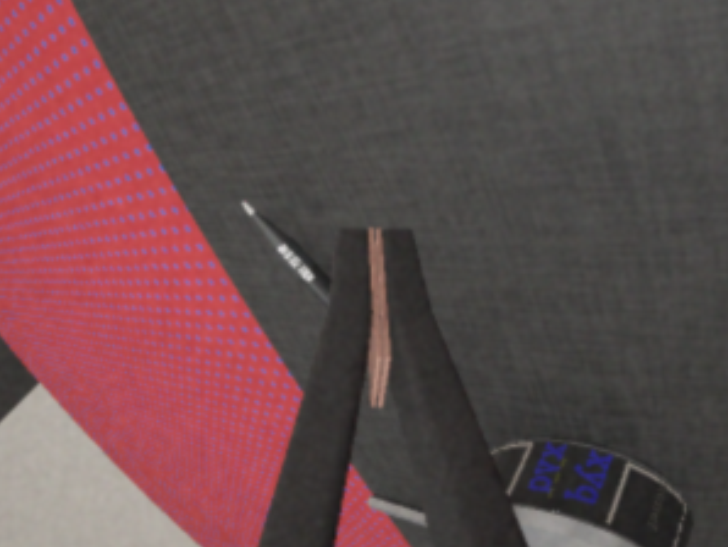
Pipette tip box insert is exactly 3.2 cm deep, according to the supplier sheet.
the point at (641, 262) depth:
14.4 cm.
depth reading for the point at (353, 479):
32.7 cm.
